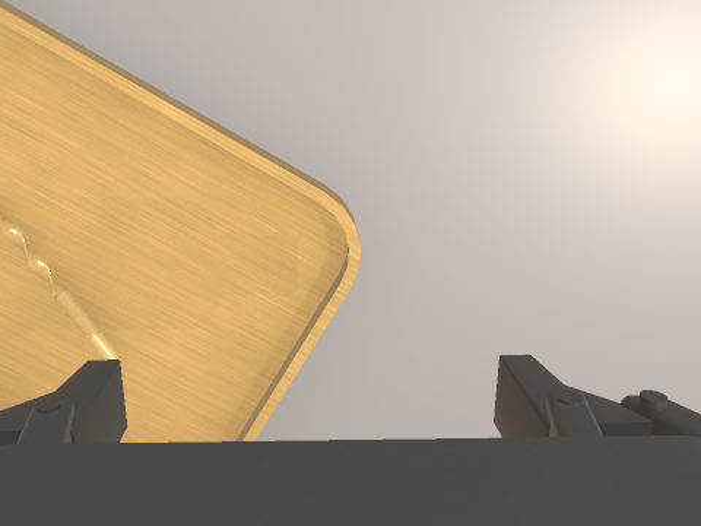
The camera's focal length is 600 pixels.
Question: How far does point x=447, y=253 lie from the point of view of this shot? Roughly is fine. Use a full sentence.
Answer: The distance from the camera to point x=447, y=253 is 23 centimeters.

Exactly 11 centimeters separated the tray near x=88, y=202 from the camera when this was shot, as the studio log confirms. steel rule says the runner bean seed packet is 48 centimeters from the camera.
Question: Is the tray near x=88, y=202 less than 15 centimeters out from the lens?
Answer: yes

